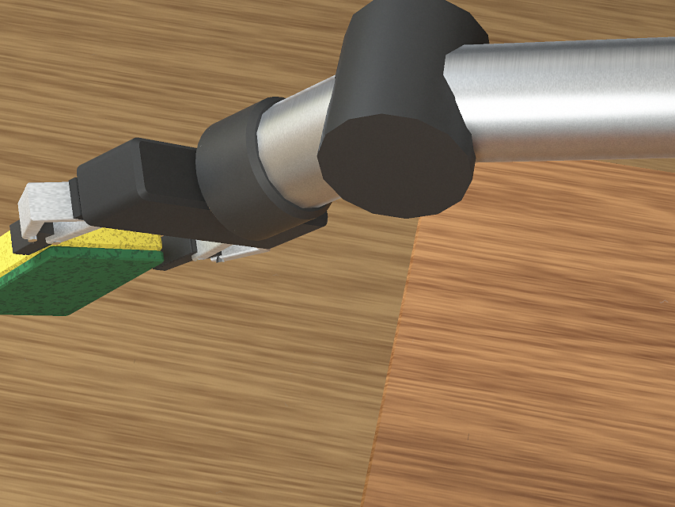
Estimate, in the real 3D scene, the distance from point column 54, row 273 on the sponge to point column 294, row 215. 15.8 centimetres
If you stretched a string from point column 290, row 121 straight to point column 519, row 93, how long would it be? 11.3 centimetres
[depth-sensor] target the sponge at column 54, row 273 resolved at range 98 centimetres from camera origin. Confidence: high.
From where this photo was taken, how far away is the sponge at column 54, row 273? 98 centimetres
